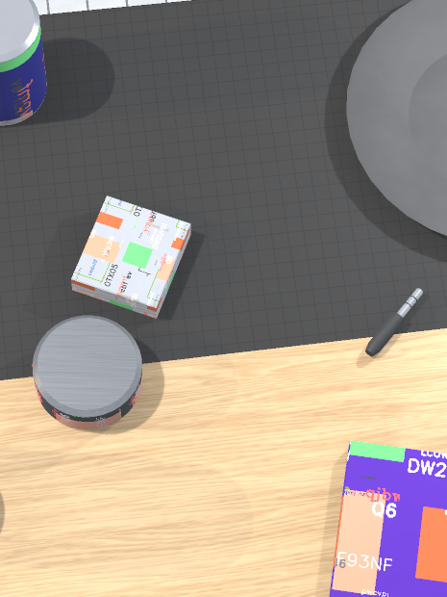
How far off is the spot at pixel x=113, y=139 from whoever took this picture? 1.79 m.
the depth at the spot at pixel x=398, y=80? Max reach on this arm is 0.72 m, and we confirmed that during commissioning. 1.81 m.
